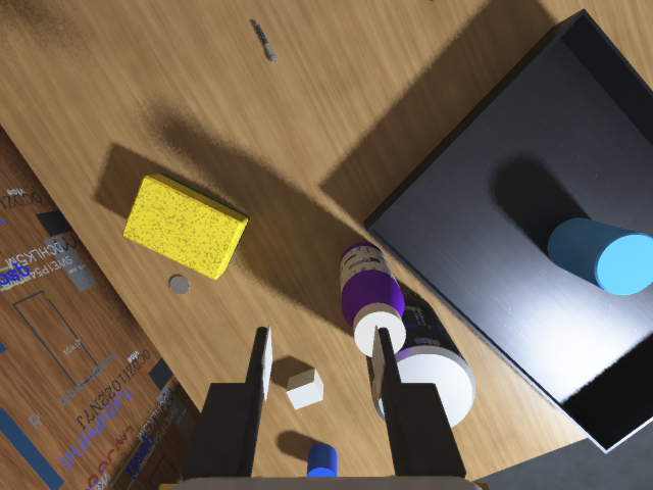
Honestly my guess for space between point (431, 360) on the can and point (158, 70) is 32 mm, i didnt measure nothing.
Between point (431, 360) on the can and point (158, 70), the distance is 321 mm.
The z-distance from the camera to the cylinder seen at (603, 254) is 271 mm.
